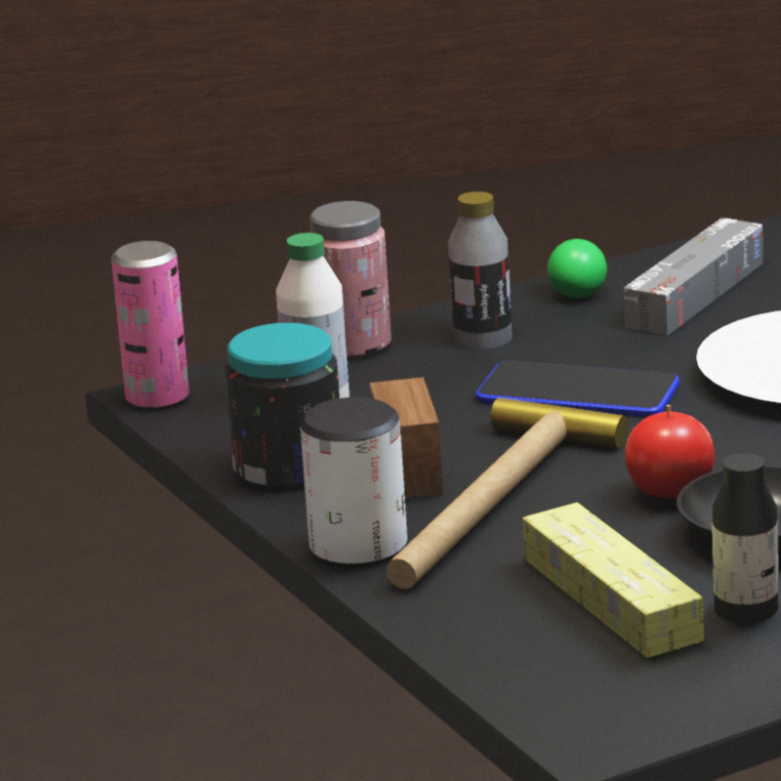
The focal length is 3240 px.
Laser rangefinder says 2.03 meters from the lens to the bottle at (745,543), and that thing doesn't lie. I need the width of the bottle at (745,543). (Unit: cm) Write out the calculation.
Depth ≈ 203.0 cm (your figure)
Edge pixels: (713, 538), (778, 537)
Size in the image = √((778 - 713)² + (538 - 537)²) = 65 px
Actual size = depth · size in the image / focal length = 203.0 · 65 / 3240 = 4.1 cm
